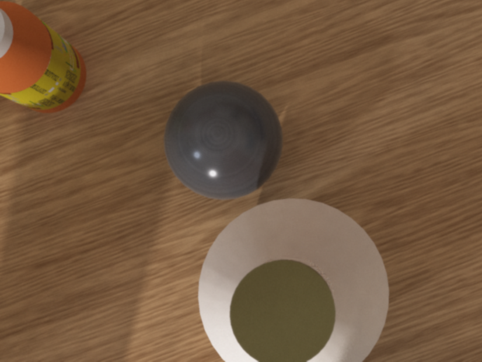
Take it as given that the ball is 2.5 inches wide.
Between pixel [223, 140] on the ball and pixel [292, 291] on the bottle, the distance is 9.6 inches.
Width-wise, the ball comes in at 2.5 inches.
